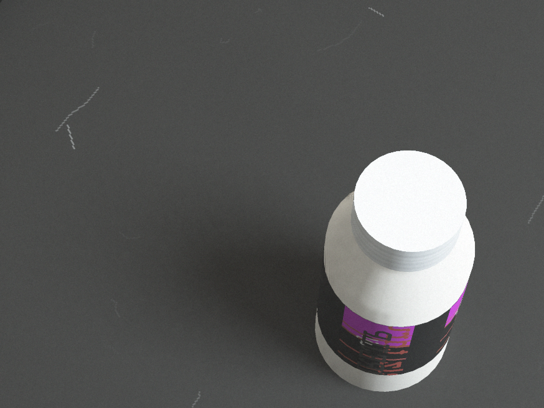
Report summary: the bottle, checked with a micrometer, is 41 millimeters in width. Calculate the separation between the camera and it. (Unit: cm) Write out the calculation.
Actual size = 4.1 cm (from the question)
Opposite edges: (323, 253), (465, 288)
Size in the image = √((465 − 323)² + (288 − 253)²) = 146 px
Focal length ≈ 1590 px
Depth = focal length × actual size ÷ size in the image = 1590 × 4.1 ÷ 146 = 44.7 cm
